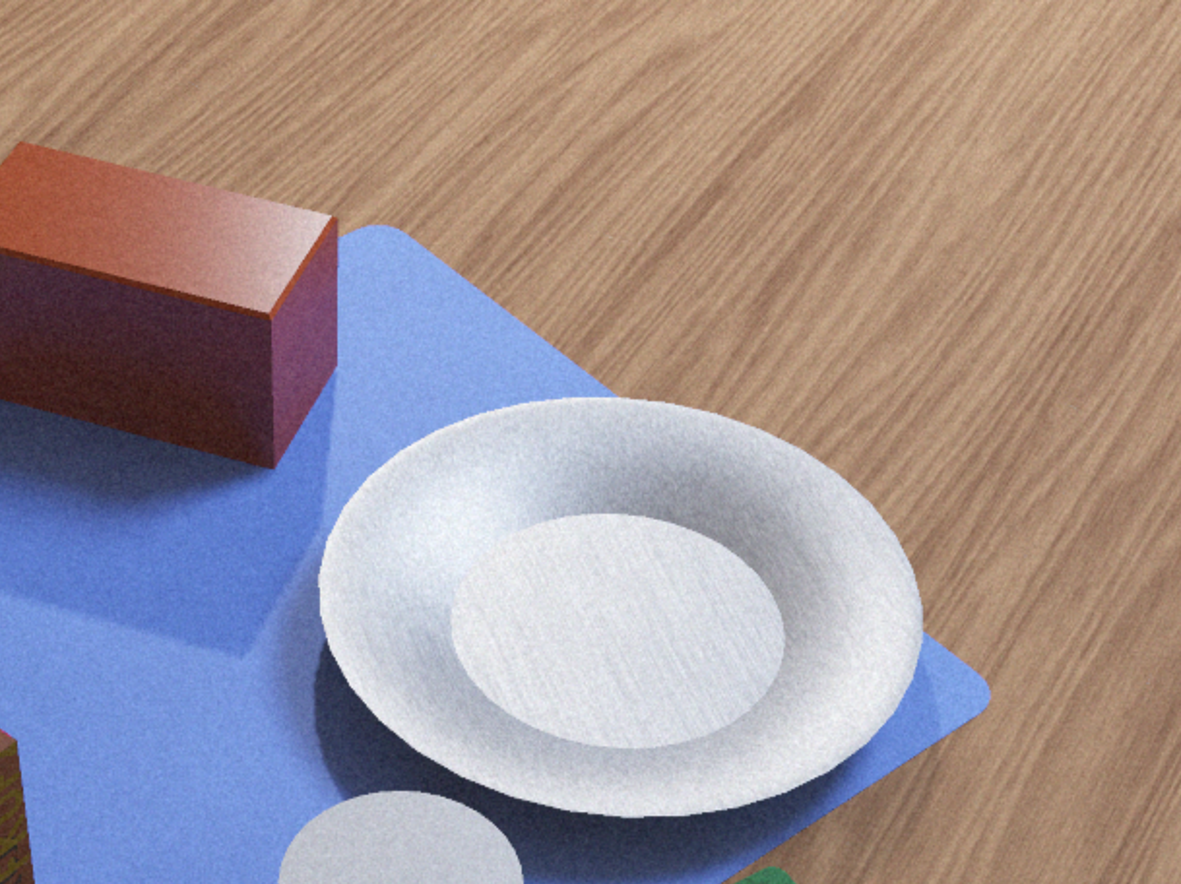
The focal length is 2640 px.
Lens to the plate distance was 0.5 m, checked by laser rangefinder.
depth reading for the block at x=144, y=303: 0.5 m.
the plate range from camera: 0.5 m.
